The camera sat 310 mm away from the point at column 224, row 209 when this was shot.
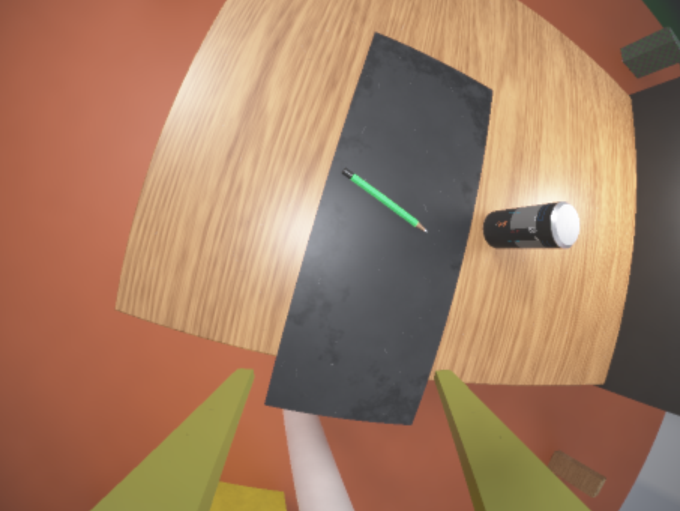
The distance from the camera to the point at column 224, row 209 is 310 mm.
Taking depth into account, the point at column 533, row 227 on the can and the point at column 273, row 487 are 1330 mm apart.
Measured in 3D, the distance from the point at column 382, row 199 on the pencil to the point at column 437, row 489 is 1550 mm.
